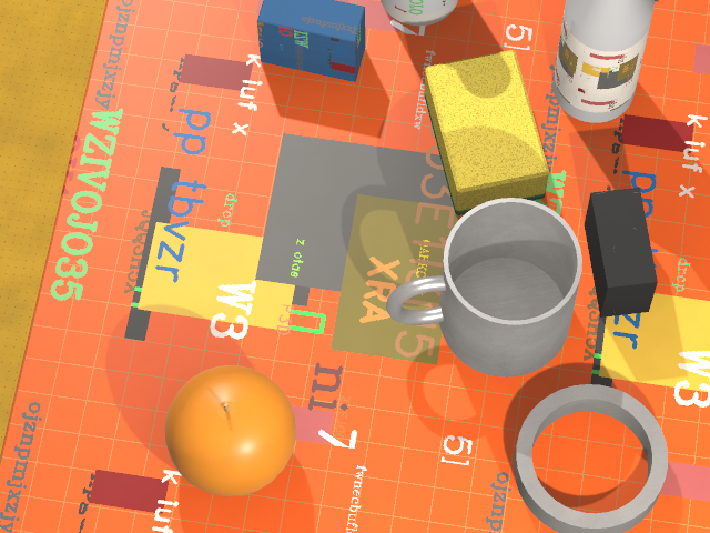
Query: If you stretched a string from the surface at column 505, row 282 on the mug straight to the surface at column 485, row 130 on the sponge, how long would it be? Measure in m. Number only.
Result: 0.1
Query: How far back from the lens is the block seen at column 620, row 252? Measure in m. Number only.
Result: 1.45
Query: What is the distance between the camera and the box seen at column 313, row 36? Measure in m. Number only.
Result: 1.51
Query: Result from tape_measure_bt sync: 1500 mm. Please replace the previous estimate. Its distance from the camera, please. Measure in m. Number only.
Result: 1.5
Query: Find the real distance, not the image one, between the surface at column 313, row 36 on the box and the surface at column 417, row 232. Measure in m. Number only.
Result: 0.15
